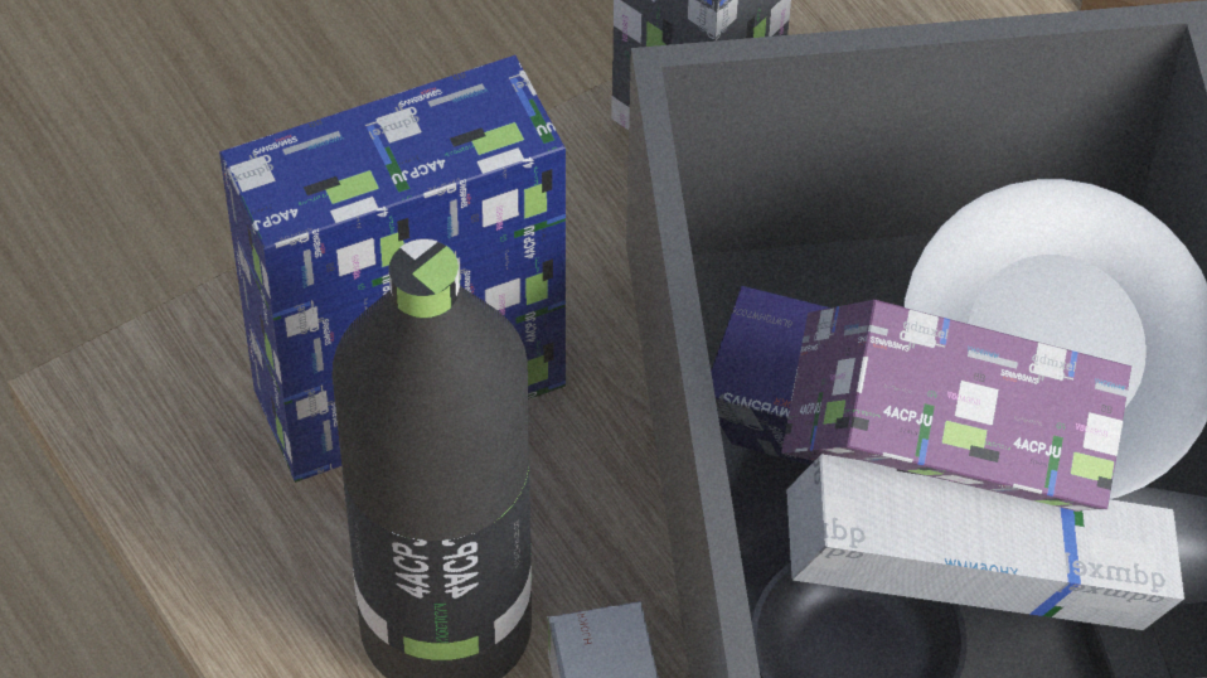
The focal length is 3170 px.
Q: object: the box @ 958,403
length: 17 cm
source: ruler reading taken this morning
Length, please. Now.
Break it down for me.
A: Actual size: about 17.0 cm (given)
There's nothing to calculate: the length is 17.0 cm.
